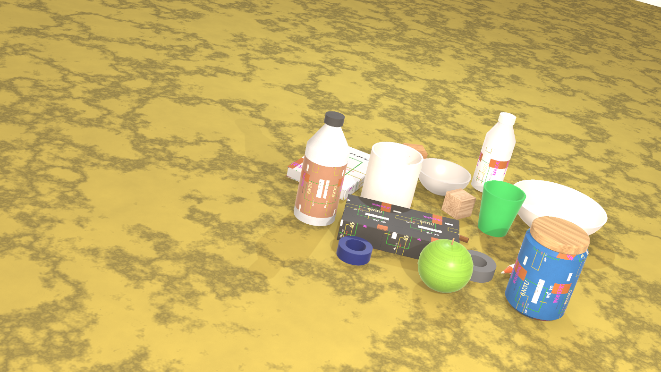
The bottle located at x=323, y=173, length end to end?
18.5 cm
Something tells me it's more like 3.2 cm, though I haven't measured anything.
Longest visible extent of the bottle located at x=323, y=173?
18.5 cm
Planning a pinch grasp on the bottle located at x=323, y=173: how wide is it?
6.6 cm
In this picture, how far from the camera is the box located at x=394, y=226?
120.1 cm
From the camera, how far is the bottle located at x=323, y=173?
118.9 cm
